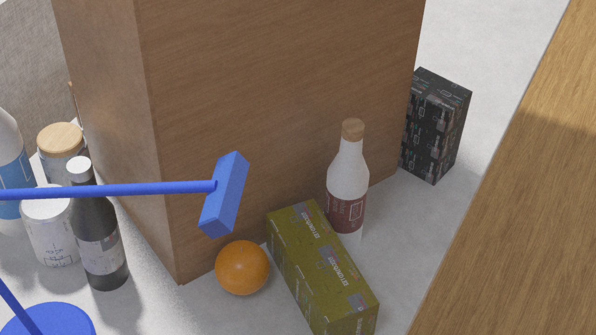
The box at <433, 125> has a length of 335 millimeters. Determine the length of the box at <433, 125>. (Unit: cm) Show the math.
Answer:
True span ≈ 33.5 cm, as given
Answer: 33.5 cm
